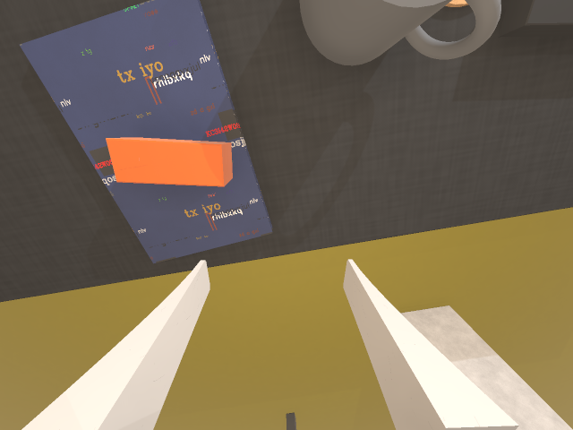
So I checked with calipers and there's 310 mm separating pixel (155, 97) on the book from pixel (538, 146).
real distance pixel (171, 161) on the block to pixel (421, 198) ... 207 mm
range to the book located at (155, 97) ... 142 mm
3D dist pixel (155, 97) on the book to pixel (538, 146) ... 310 mm
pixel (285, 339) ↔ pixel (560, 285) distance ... 1661 mm
